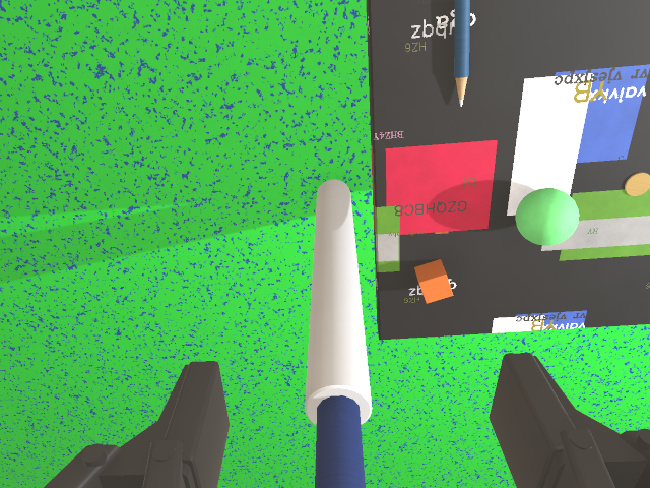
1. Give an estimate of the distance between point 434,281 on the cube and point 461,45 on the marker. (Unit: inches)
The 3D distance between point 434,281 on the cube and point 461,45 on the marker comes to 9.1 inches.
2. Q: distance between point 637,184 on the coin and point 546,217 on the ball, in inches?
Measured point to point, point 637,184 on the coin and point 546,217 on the ball are 4.7 inches apart.
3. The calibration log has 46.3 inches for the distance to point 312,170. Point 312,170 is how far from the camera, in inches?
The z-distance from the camera to point 312,170 is 46.3 inches.
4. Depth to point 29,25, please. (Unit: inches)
The camera sees point 29,25 at a depth of 39.8 inches.
